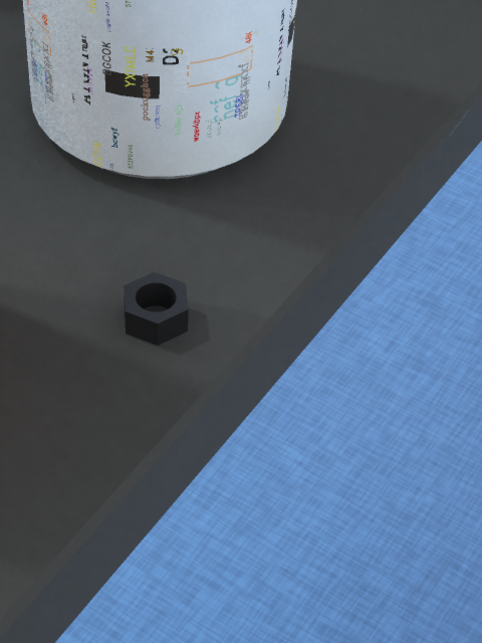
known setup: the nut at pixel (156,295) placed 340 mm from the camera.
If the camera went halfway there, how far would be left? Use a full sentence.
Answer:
That comes to 170 mm.
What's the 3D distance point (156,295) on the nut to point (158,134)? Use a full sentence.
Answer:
Taking depth into account, point (156,295) on the nut and point (158,134) are 48 mm apart.
